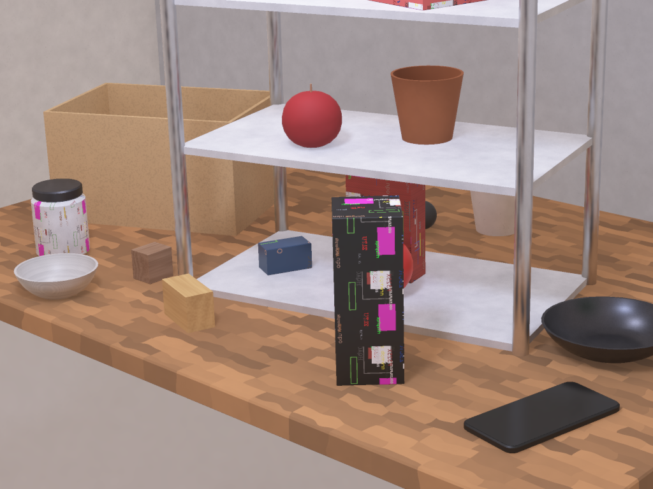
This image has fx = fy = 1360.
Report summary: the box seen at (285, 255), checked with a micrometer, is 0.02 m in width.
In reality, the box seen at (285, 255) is 0.02 m wide.
